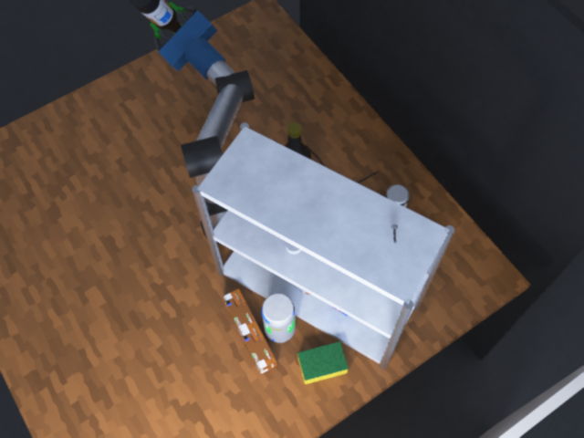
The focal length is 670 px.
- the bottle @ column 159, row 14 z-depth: 158.3cm
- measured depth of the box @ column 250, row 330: 151.2cm
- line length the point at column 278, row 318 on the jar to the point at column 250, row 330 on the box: 12.9cm
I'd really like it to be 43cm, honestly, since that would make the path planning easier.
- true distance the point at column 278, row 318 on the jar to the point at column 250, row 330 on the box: 12.9cm
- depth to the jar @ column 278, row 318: 141.1cm
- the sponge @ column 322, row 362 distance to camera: 147.7cm
